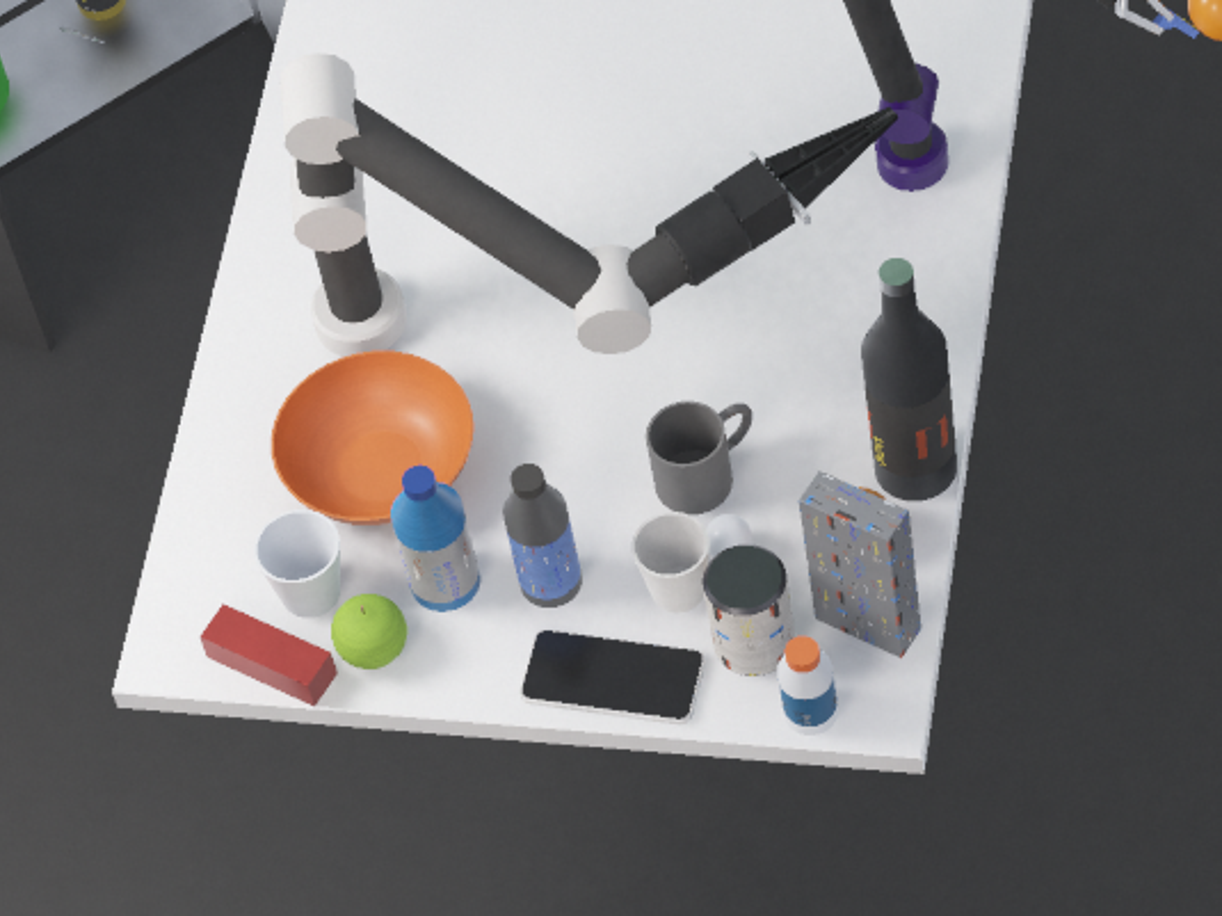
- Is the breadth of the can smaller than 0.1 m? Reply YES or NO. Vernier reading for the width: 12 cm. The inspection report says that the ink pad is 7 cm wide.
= NO
